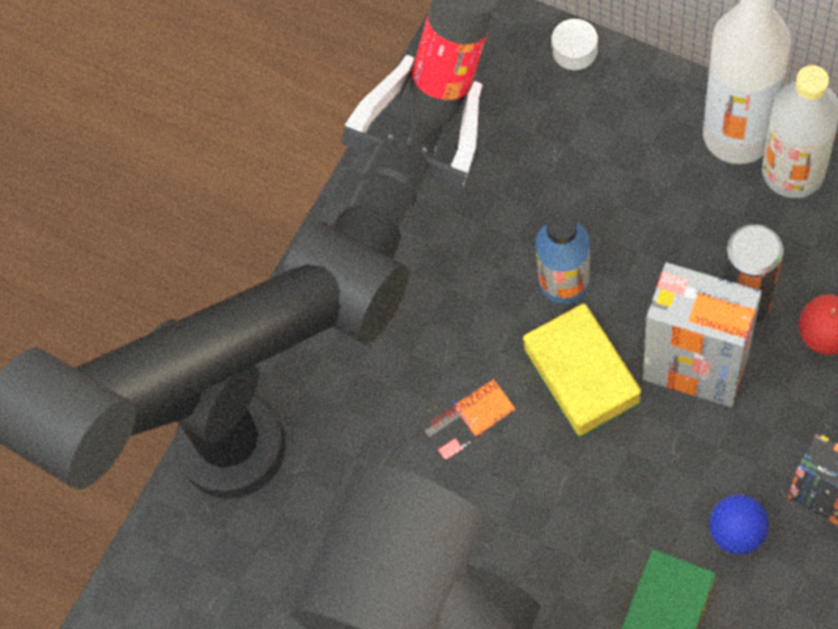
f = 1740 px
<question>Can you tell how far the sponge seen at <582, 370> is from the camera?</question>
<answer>1.72 m.</answer>
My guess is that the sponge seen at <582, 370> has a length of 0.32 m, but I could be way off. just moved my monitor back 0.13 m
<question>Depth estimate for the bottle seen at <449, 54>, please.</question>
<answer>1.69 m.</answer>
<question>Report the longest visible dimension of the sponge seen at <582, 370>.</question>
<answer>0.12 m.</answer>
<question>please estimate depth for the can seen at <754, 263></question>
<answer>1.66 m.</answer>
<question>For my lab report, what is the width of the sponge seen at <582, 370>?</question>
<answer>0.08 m.</answer>
